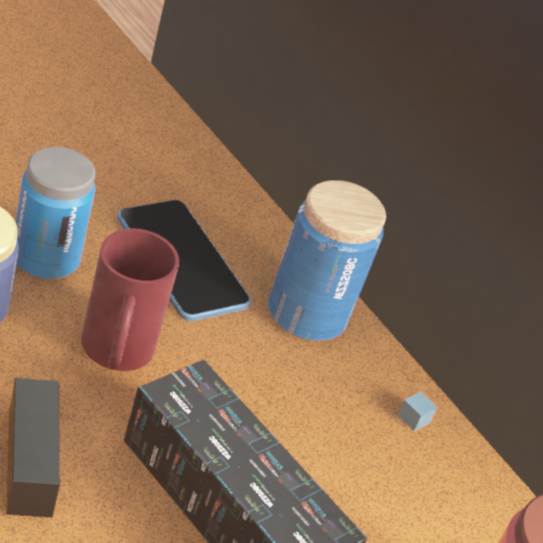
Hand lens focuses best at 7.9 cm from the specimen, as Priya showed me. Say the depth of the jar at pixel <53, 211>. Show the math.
Physical size ≈ 12.2 cm
Opposite edges: (40, 276), (65, 147)
Size in the image = √((65 − 40)² + (276 − 147)²) = 131 px
Focal length ≈ 1370 px
Depth = focal length × physical size / size in the image = 1370 × 12.2 / 131 = 127.6 cm
